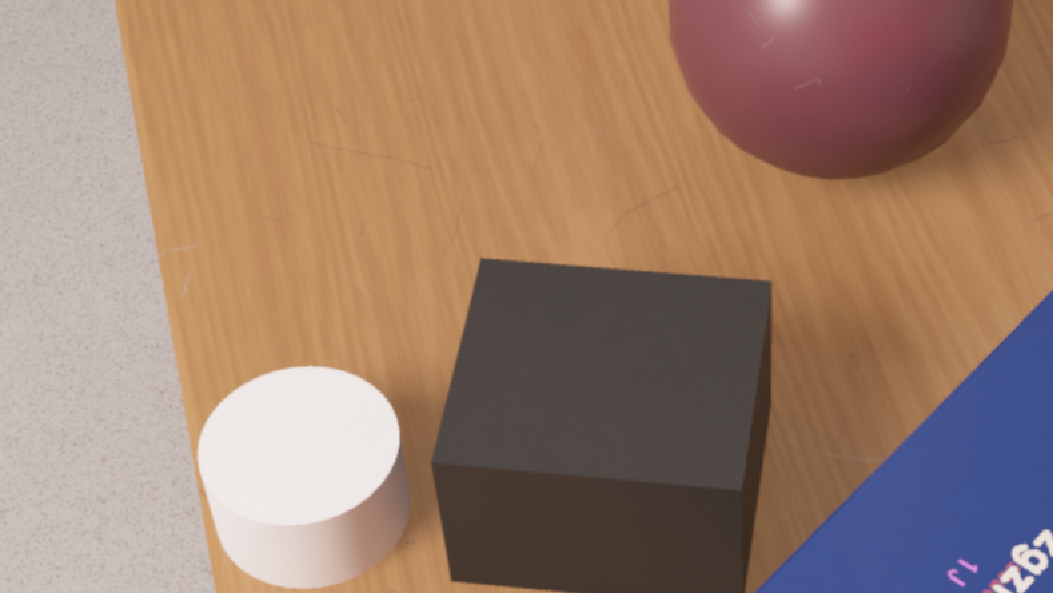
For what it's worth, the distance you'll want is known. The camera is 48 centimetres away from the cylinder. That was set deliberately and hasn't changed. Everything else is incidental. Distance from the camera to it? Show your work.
Depth = 48.0 cm (your figure)
Answer: 48.0 cm
